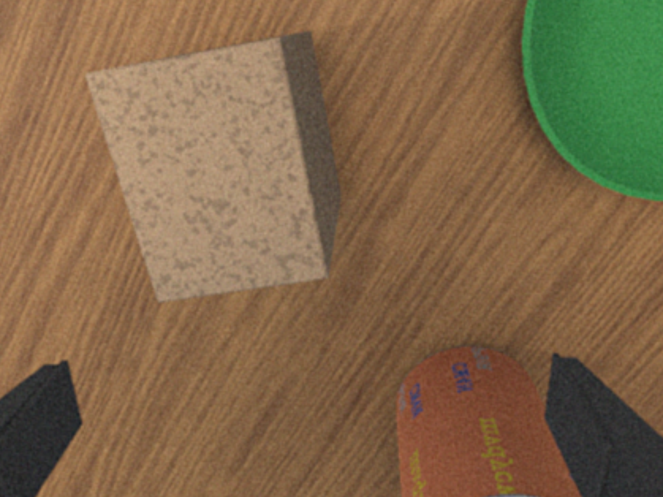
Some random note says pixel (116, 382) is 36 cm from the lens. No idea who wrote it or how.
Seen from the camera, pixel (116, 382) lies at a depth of 32 cm.
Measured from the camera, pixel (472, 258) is 29 cm away.
